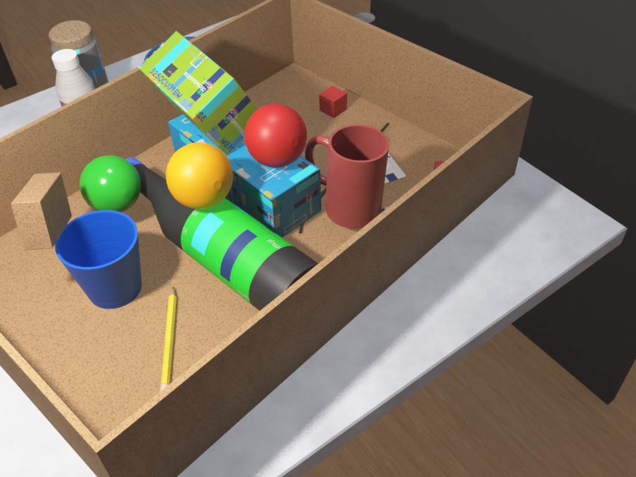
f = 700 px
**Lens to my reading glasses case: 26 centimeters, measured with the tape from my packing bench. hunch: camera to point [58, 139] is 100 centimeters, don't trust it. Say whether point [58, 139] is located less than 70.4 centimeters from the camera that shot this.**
no

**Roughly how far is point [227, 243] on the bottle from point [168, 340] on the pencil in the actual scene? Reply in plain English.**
Approximately 11.7 centimeters.

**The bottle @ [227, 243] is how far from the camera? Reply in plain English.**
Around 72.9 centimeters.

